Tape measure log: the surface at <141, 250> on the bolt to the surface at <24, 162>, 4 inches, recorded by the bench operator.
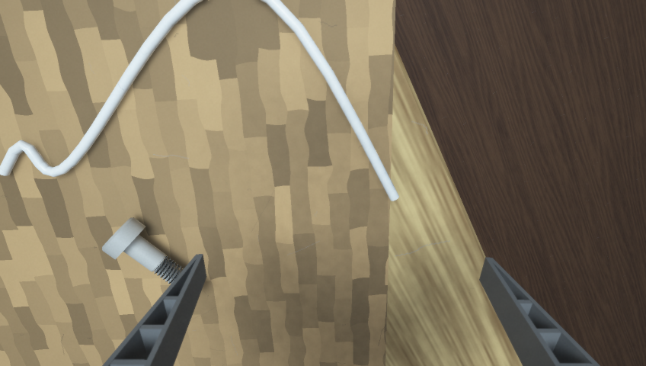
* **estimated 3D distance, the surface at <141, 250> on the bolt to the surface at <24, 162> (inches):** 4
